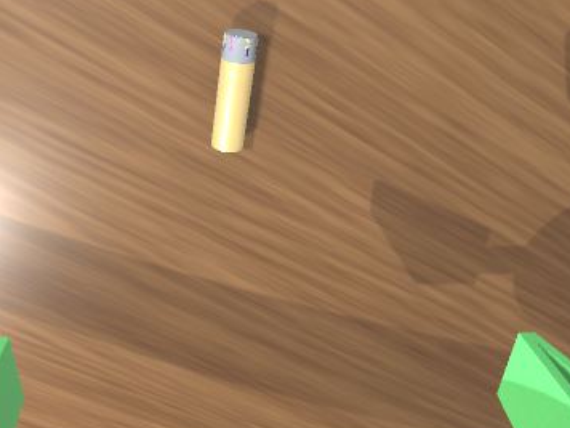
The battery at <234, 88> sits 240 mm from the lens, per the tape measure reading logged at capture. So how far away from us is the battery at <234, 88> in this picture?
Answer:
Depth: 240 mm.
